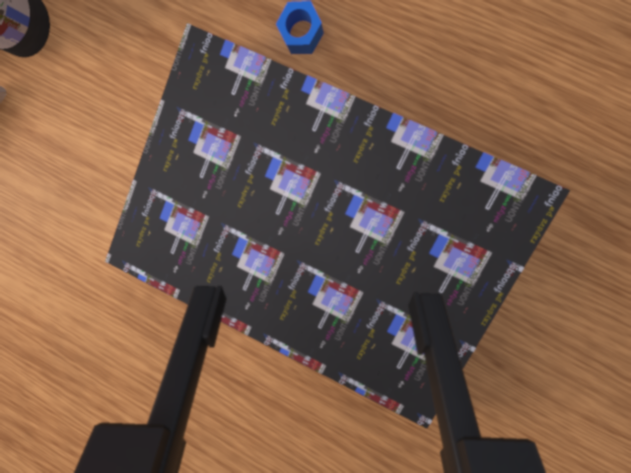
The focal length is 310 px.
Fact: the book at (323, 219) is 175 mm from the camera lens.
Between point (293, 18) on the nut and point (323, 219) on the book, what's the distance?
~122 mm
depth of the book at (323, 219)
175 mm
